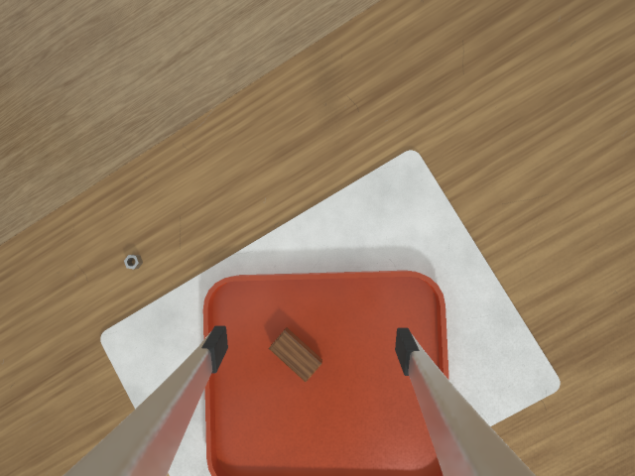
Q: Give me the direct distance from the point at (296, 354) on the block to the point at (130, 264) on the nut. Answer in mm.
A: 180
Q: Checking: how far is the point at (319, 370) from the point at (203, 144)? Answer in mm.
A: 237
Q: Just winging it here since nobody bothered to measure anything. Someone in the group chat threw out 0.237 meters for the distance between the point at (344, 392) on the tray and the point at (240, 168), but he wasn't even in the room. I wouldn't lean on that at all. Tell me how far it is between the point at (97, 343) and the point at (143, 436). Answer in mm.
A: 245
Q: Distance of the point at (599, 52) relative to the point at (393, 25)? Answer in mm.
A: 180
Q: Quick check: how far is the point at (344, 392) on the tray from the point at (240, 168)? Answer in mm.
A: 226
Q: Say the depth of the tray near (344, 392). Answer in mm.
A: 264
